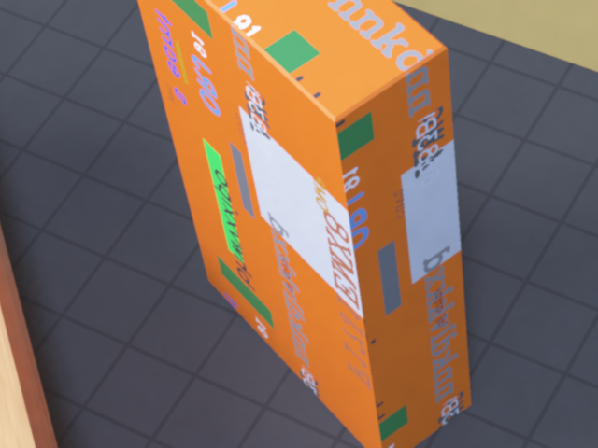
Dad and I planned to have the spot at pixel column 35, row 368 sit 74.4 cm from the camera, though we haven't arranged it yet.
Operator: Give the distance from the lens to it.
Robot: The spot at pixel column 35, row 368 sits 63.4 cm from the camera.
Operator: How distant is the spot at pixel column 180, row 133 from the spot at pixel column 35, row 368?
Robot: From the spot at pixel column 35, row 368 to the spot at pixel column 180, row 133 it is 10.4 cm.
